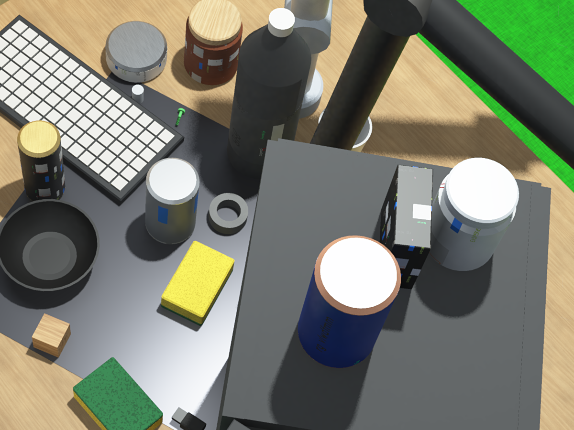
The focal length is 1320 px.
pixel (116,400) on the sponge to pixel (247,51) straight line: 18in
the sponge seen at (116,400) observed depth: 63in
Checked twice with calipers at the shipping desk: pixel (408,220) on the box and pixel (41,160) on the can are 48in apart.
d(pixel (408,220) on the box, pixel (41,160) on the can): 48in
